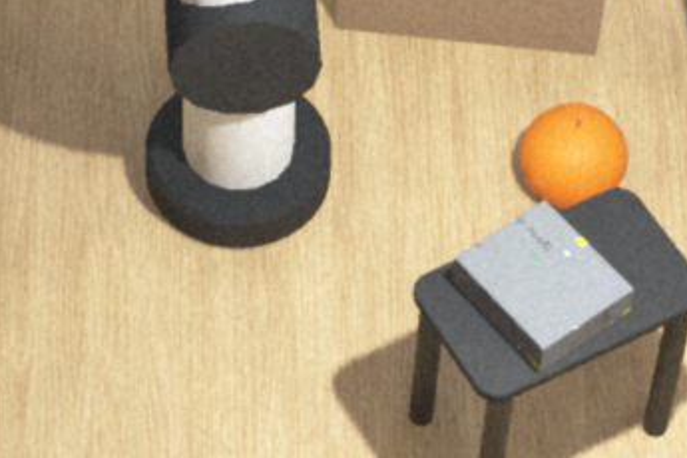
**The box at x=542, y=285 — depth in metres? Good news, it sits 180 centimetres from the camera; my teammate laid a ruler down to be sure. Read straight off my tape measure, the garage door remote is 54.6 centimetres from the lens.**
1.8

